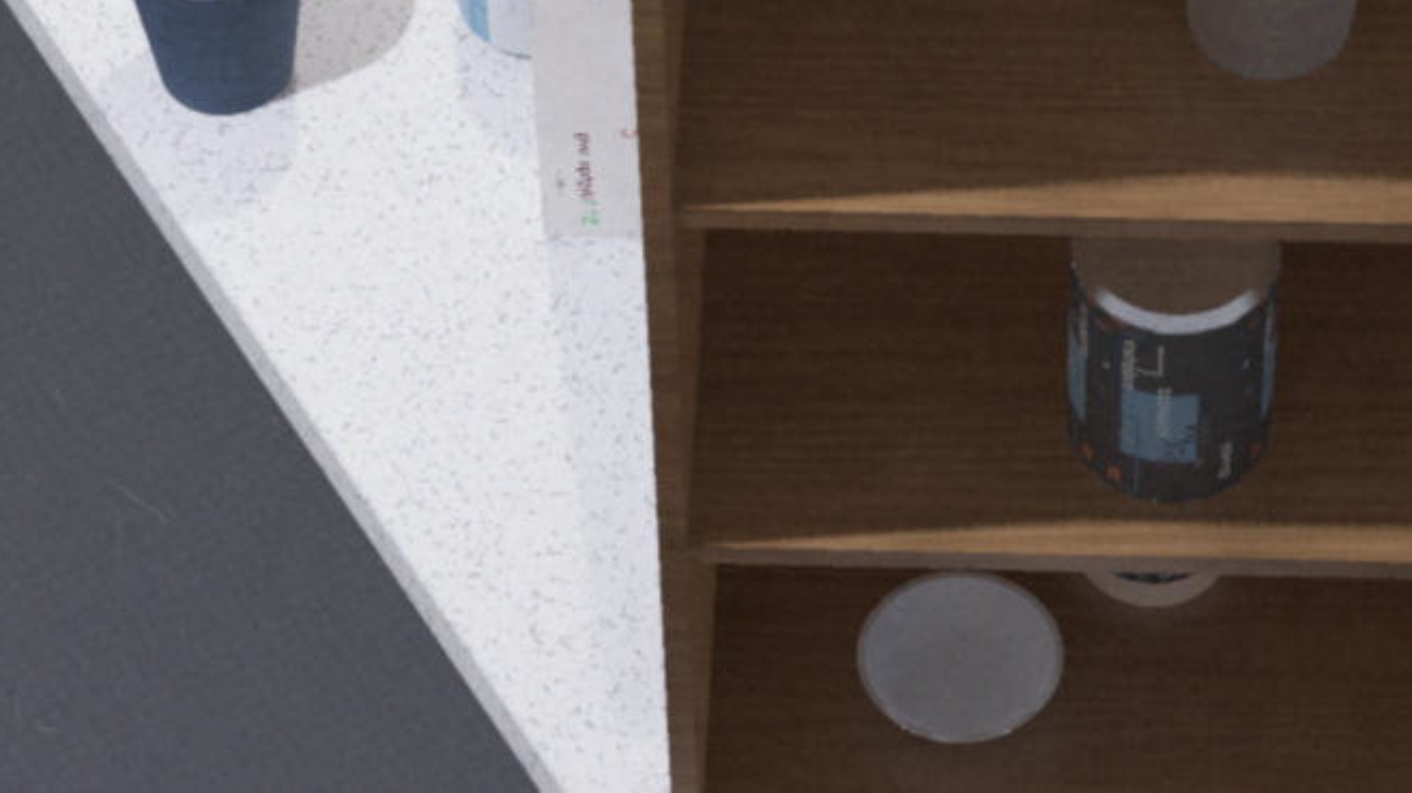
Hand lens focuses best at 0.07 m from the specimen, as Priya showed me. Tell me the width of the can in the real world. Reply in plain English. It's about 0.07 m across.
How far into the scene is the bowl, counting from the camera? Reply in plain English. It's about 2.82 m away.
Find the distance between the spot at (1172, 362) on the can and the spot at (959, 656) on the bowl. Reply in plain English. roughly 0.3 m
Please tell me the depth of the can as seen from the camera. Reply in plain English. Approximately 2.57 m.
